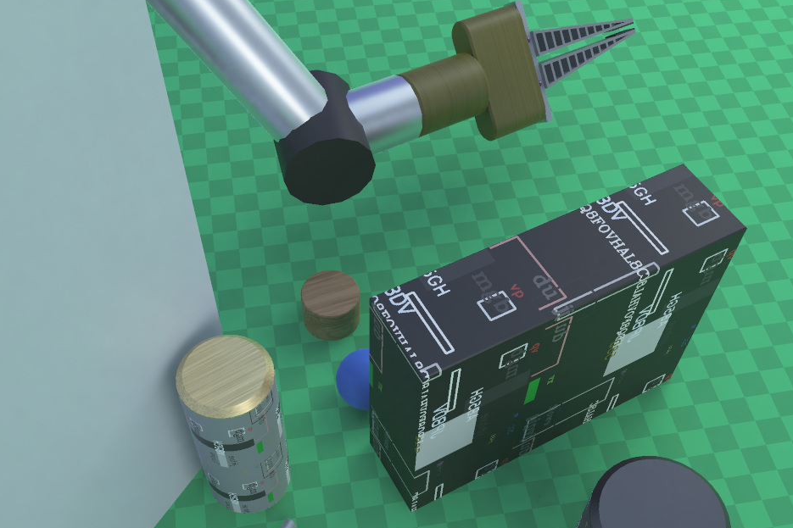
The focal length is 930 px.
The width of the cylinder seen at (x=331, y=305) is 40 millimetres.
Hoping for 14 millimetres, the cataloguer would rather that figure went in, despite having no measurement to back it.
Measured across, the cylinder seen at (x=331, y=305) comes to 40 millimetres.
